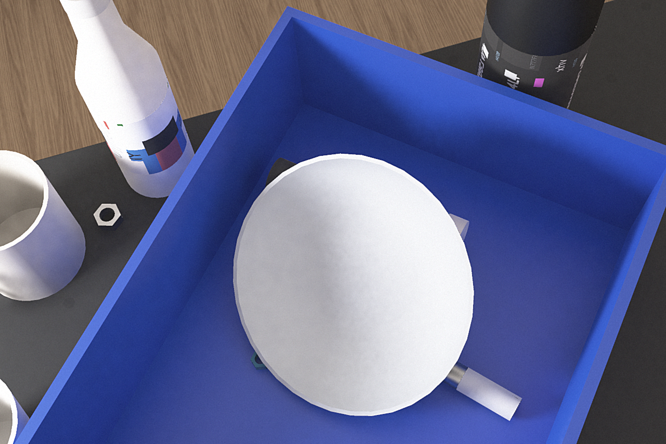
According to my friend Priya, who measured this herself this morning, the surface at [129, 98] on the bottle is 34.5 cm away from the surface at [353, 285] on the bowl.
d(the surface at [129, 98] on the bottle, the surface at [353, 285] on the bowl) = 34.5 cm
